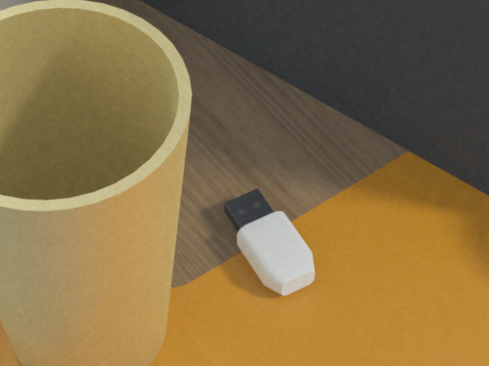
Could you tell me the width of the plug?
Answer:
The plug has a width of 0.017 metres.
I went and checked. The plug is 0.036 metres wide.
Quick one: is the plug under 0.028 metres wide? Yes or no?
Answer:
No.
